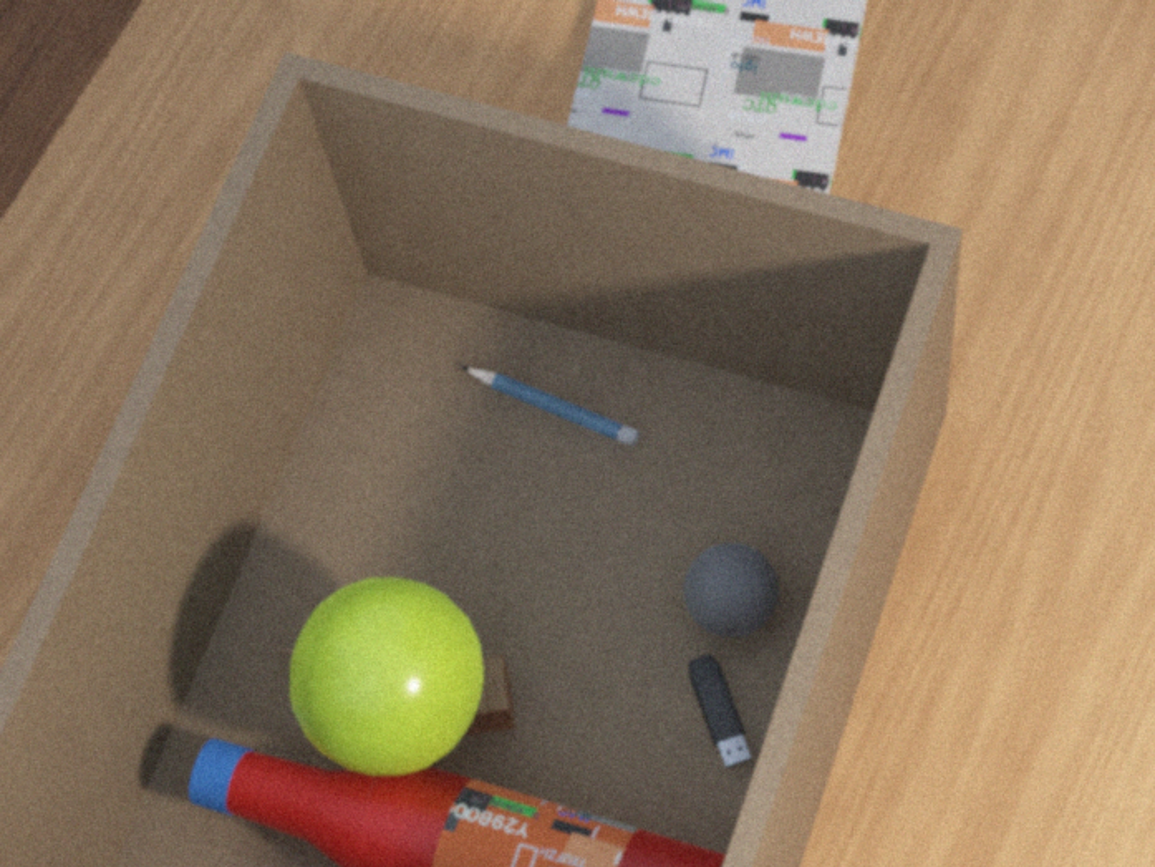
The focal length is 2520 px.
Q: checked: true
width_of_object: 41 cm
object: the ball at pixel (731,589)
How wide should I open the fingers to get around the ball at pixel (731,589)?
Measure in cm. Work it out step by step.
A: 41 cm can't be right, so I'll go by the picture.
Depth ≈ 112.2 cm
Opposite edges: (697, 557), (763, 622)
Apparent span = √((763 - 697)² + (622 - 557)²) = 93 px
Physical span = depth × apparent span / focal length = 112.2 × 93 / 2520 = 4.1 cm
